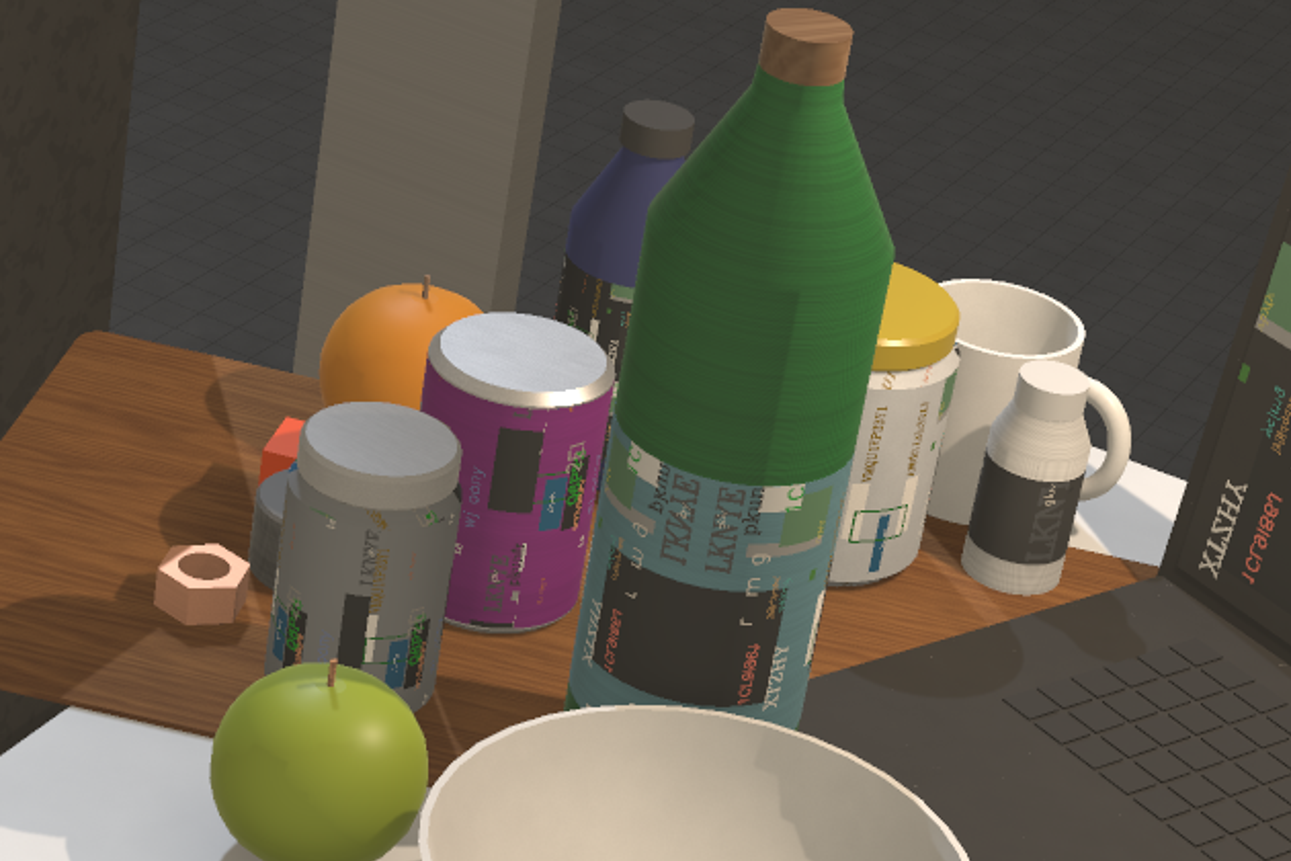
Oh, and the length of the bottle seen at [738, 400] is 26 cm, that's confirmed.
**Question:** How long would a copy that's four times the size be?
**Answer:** 104 cm

